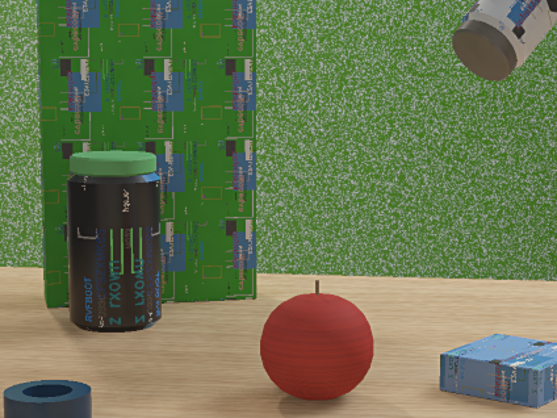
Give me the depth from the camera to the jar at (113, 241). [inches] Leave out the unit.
44.4
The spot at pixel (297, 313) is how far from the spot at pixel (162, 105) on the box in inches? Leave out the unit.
14.9
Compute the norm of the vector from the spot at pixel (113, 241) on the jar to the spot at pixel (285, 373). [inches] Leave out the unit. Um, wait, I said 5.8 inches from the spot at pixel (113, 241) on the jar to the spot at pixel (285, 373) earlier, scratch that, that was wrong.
10.6
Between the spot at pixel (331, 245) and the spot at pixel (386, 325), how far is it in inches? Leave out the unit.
121.1
